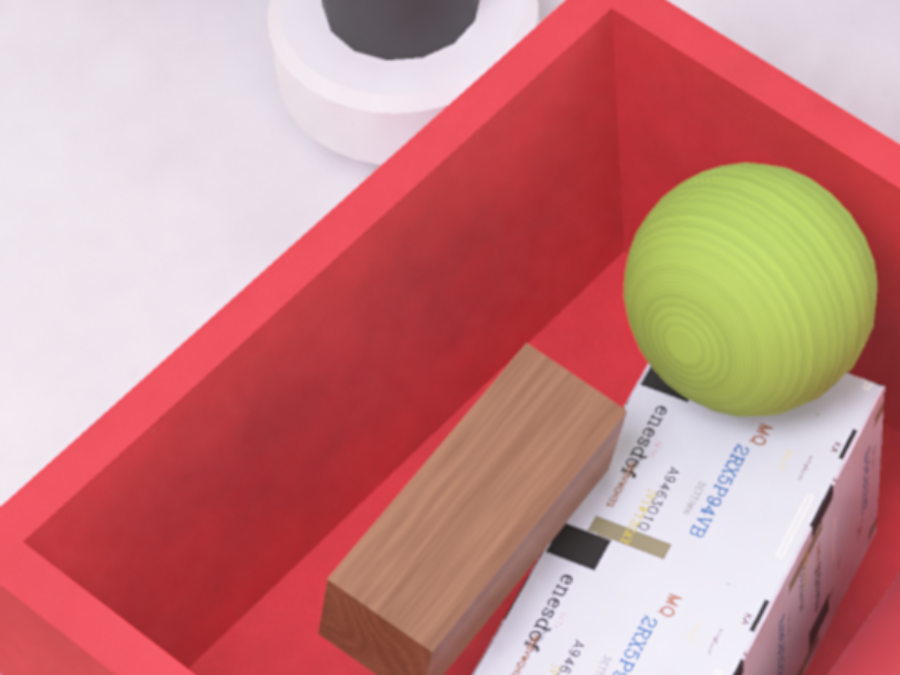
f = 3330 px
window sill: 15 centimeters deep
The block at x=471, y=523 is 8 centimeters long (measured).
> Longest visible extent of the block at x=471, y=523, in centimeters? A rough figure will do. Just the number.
8
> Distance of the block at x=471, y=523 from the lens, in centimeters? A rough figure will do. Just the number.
73
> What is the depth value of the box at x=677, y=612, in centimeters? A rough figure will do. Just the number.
75
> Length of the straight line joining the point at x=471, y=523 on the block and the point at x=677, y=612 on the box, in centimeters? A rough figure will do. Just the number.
5
